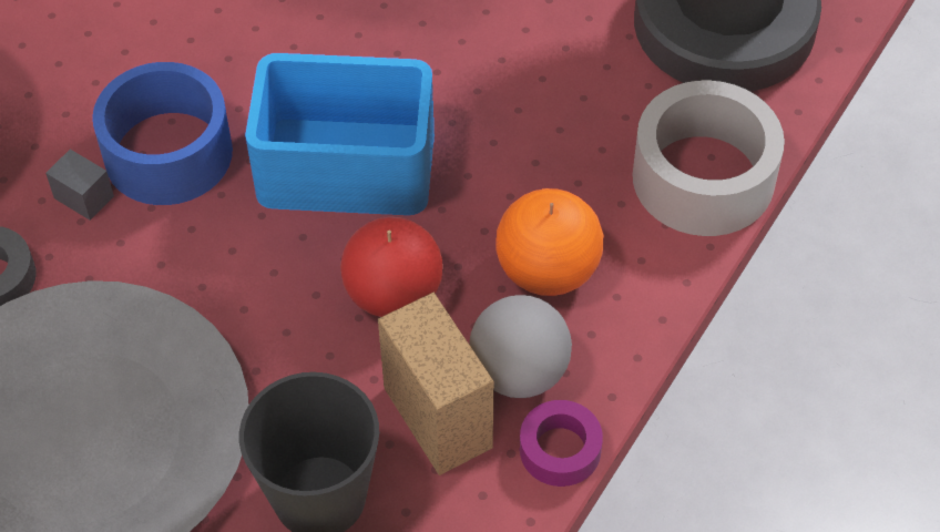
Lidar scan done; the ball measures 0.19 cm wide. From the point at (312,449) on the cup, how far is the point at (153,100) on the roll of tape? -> 31.3 cm
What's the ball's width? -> Roughly 5.9 cm. The 0.19 cm figure must have the wrong number or unit.
